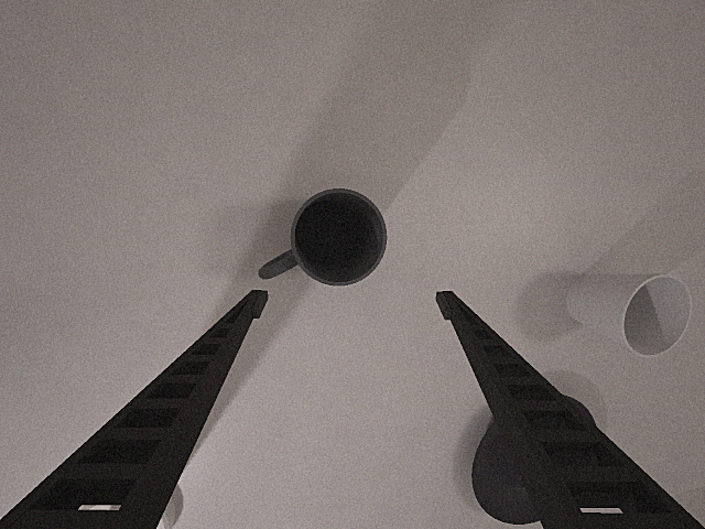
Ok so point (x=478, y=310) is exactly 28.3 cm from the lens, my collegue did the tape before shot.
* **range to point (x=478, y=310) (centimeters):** 28.3
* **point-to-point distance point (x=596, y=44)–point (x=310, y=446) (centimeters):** 44.5
